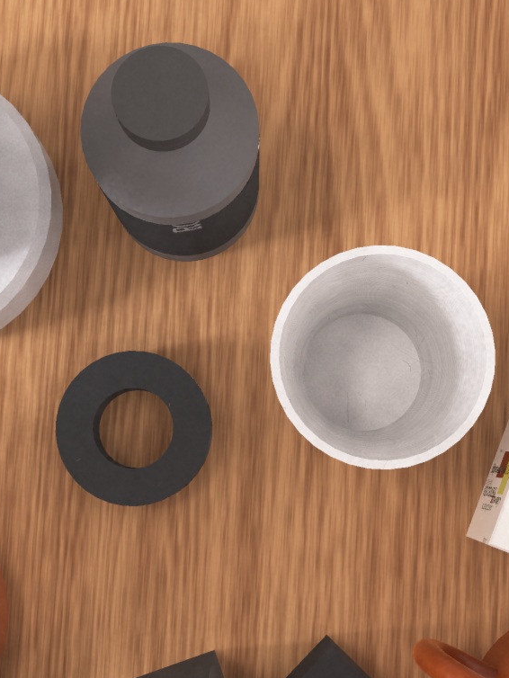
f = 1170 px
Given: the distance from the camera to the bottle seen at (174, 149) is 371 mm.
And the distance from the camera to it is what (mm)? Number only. 371
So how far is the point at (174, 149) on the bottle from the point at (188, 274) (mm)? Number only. 122
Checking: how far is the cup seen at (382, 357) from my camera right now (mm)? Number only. 481
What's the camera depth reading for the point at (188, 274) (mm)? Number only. 488
